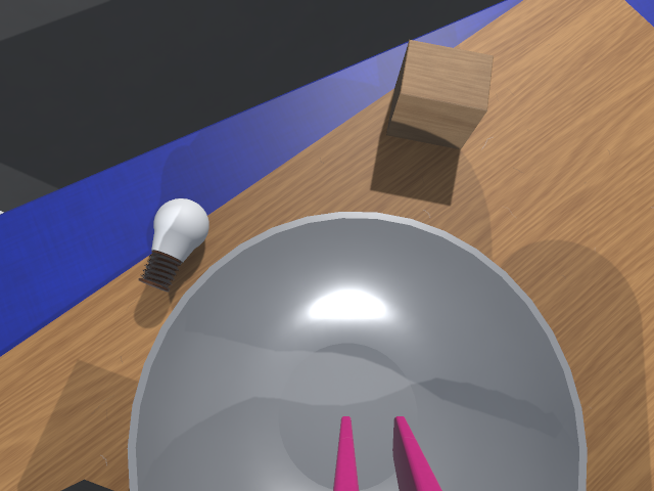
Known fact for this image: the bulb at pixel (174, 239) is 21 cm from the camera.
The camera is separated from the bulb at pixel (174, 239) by 21 cm.
